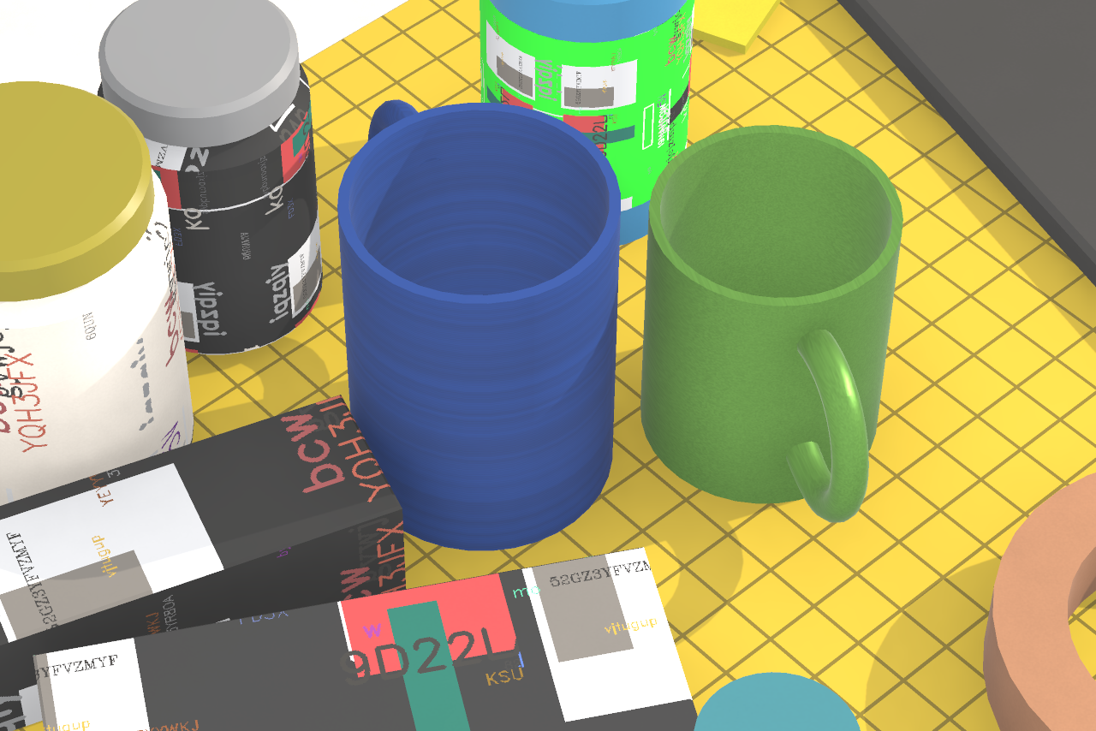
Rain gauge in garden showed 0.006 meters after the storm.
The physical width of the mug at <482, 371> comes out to 0.073 meters.
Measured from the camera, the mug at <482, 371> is 0.819 meters away.
